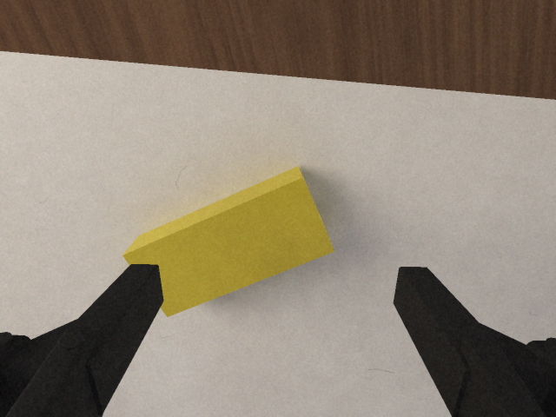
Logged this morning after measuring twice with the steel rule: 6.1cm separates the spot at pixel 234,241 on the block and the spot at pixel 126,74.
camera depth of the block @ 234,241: 10.5cm
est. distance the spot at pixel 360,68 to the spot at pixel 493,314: 11.5cm
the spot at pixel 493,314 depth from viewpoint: 13.7cm
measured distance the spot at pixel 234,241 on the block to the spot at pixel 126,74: 6.1cm
